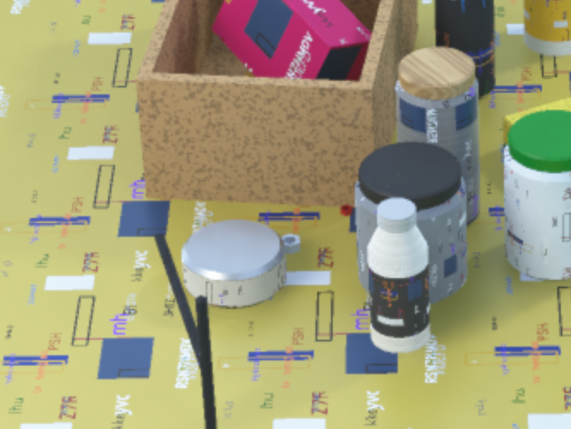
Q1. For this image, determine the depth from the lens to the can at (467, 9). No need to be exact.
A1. The can at (467, 9) sits 9 feet from the camera.

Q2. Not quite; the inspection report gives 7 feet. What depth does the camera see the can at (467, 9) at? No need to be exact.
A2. Along the camera's viewing axis, the can at (467, 9) is 7 feet out.

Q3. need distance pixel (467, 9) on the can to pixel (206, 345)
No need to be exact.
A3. Straight-line distance, pixel (467, 9) on the can to pixel (206, 345): 2 feet.

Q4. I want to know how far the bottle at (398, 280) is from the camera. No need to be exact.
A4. The bottle at (398, 280) is at a depth of 6 feet.

